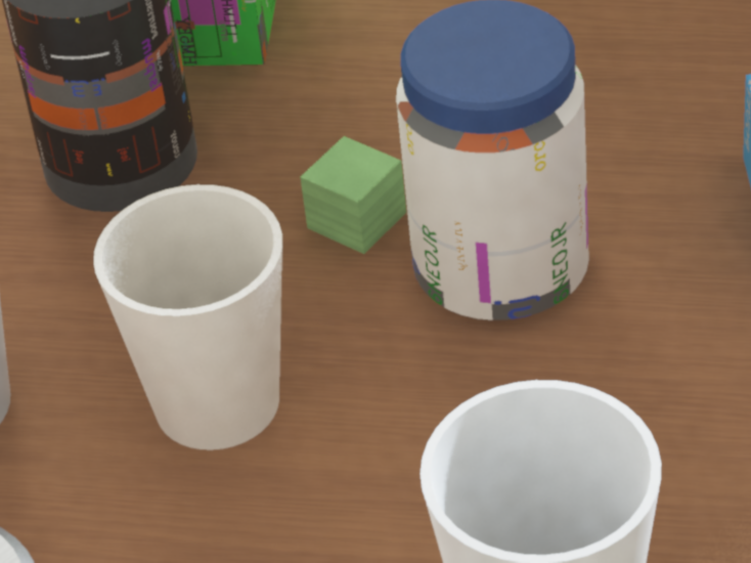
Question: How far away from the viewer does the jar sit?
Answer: ~33.3 inches.

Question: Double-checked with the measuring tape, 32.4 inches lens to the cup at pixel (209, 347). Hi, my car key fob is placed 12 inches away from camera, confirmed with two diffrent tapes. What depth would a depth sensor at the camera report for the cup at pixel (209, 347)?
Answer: 32.4 inches.

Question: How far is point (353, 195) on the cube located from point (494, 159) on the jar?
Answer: ~3.9 inches.

